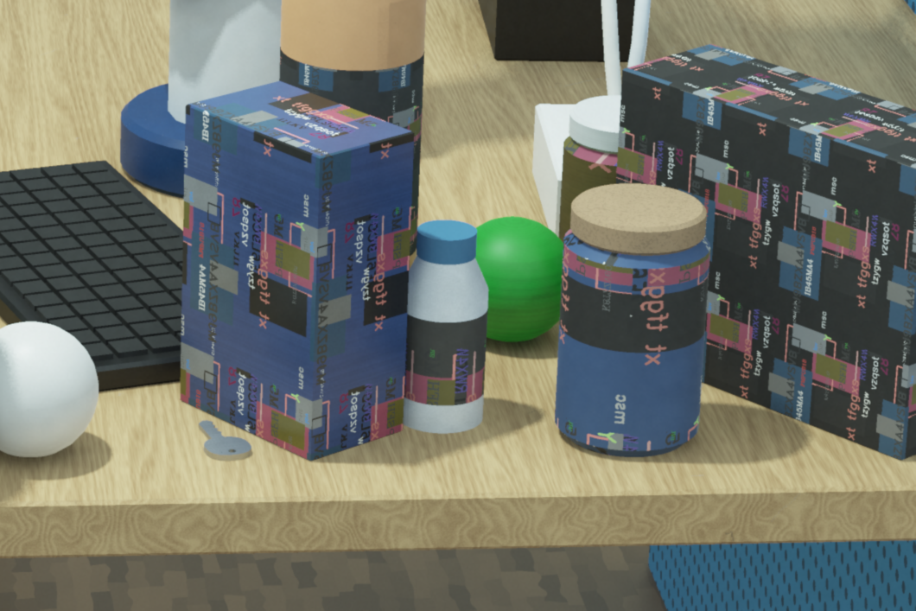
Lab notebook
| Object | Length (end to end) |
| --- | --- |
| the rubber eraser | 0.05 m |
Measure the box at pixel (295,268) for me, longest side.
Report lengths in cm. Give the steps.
Depth ~ 216.0 cm
Edge pixels: (293, 452), (300, 89)
Size in the image = sqrt((300 - 293)**2 + (452 - 89)**2) = 363 px
Focal length ~ 4330 px
Real size = depth * size in the image / focal length = 216.0 * 363 / 4330 = 18.1 cm
